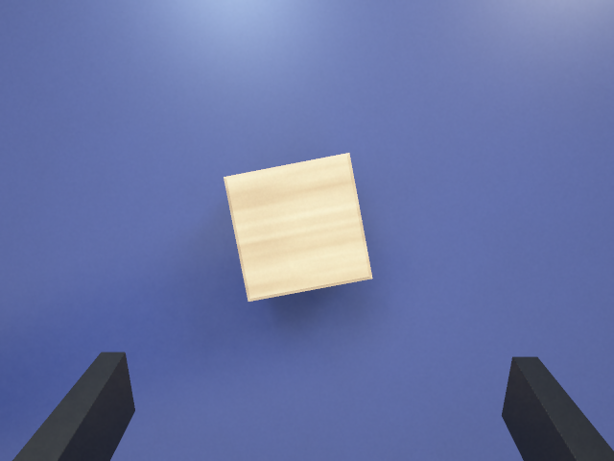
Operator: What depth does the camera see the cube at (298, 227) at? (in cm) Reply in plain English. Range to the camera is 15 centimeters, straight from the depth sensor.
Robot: According to the information above, 15 centimeters.
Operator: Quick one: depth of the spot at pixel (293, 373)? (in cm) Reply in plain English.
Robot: 19.4 centimeters from the camera.
